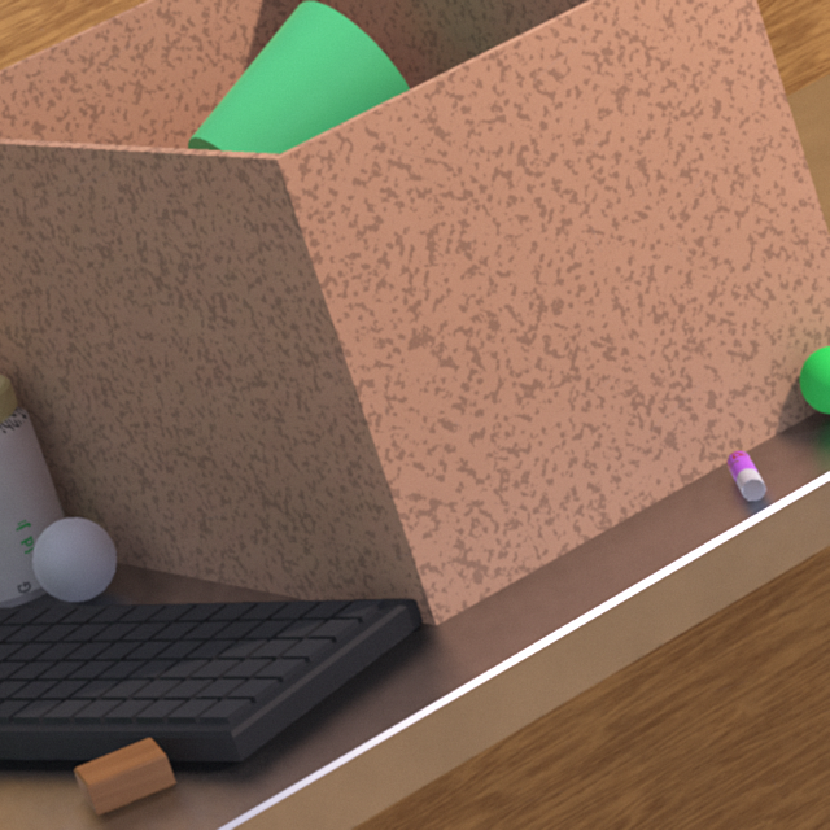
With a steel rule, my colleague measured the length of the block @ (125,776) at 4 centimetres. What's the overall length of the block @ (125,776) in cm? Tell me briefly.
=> The overall length of the block @ (125,776) works out to 4 centimetres.
